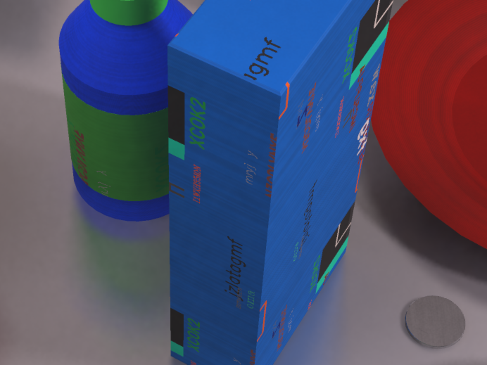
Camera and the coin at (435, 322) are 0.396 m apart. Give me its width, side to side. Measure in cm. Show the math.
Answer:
Depth = 39.6 cm, as given
Opposite edges: (406, 312), (463, 331)
Size in the image = √((463 - 406)² + (331 - 312)²) = 60 px
Focal length ≈ 1300 px
Real size = depth · size in the image / focal length = 39.6 · 60 / 1300 = 1.8 cm
